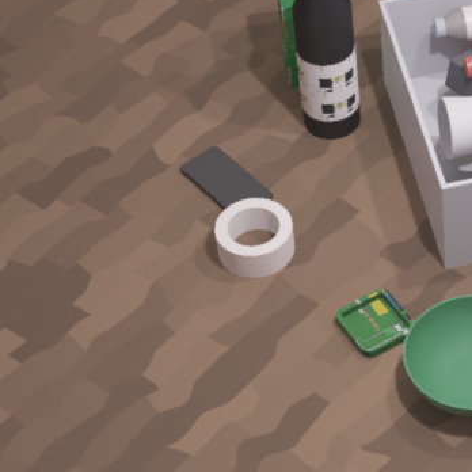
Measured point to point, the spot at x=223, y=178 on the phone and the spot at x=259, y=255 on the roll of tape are 0.2 m apart.
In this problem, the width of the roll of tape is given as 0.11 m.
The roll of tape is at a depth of 2.96 m.
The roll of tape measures 0.11 m across.
